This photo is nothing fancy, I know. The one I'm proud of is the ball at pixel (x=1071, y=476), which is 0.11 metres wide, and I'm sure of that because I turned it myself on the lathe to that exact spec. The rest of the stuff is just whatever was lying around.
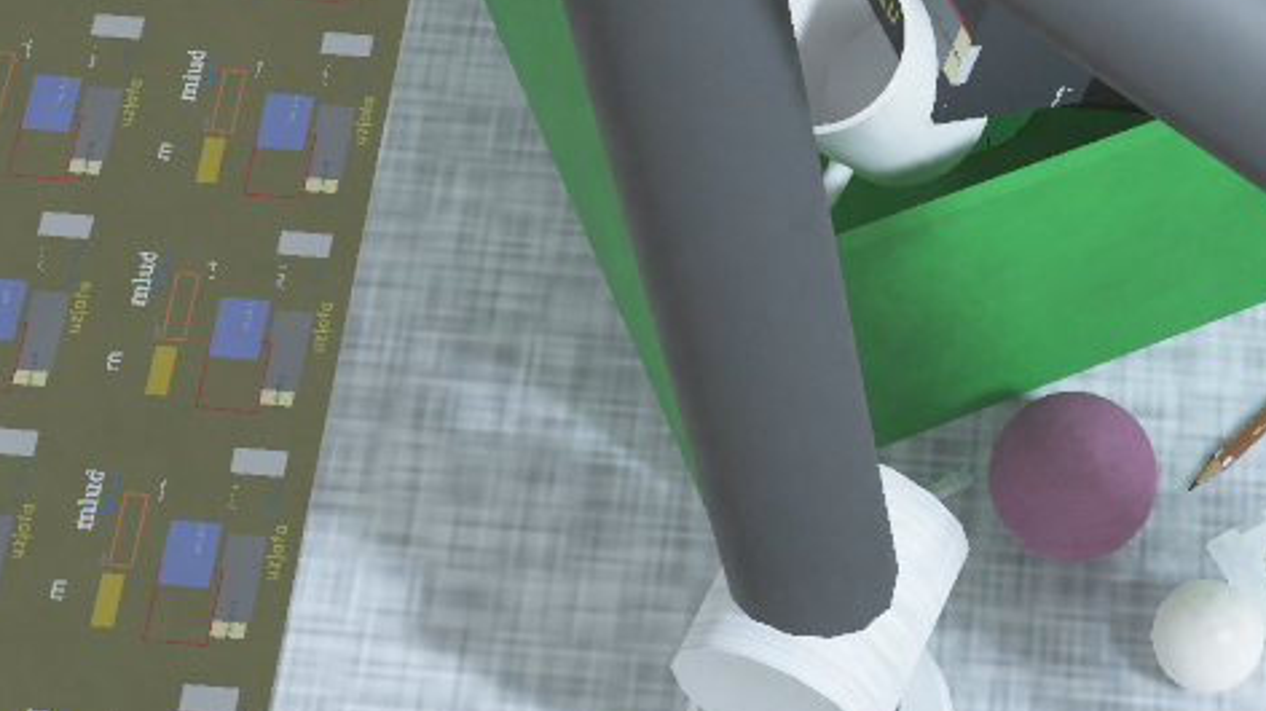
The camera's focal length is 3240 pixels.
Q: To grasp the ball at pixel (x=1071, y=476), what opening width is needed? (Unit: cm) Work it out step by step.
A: Physical size ≈ 11.0 cm (your figure)
There's nothing to calculate: the width is 11.0 cm.
